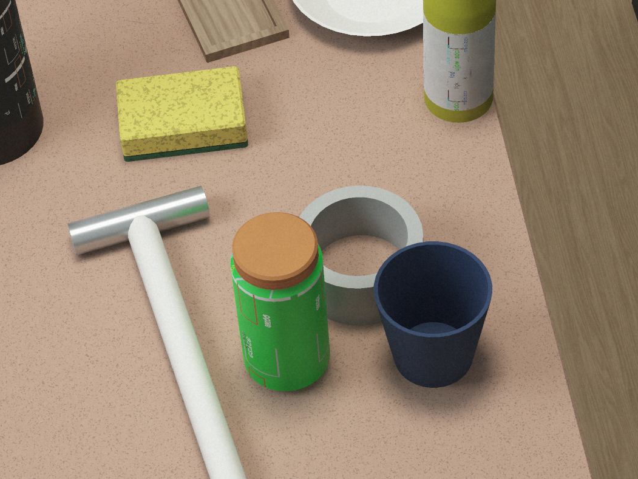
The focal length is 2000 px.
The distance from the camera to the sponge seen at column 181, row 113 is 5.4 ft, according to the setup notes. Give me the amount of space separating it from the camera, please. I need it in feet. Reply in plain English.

I'll go with the given 5.4 ft.

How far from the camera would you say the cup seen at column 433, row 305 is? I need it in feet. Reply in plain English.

It's 5 ft away.

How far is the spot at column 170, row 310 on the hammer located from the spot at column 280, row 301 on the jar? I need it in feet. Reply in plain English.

It comes to 0.5 ft.

